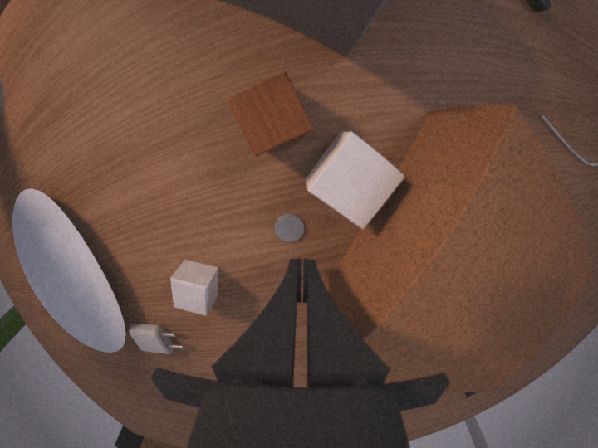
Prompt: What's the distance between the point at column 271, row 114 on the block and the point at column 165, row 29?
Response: A string stretched from the point at column 271, row 114 on the block to the point at column 165, row 29 would measure 12.1 centimeters.

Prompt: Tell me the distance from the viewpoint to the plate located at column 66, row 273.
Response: The plate located at column 66, row 273 is at a depth of 18.9 centimeters.

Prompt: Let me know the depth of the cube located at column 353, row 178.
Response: The distance from the camera to the cube located at column 353, row 178 is 11.8 centimeters.

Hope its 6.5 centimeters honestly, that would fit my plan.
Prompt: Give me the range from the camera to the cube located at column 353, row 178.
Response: Relative to the camera, the cube located at column 353, row 178 sits at a depth of 11.8 centimeters.

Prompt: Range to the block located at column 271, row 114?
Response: The z-distance from the camera to the block located at column 271, row 114 is 10.7 centimeters.

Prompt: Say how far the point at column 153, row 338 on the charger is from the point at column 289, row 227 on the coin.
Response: Straight-line distance, the point at column 153, row 338 on the charger to the point at column 289, row 227 on the coin: 18.9 centimeters.

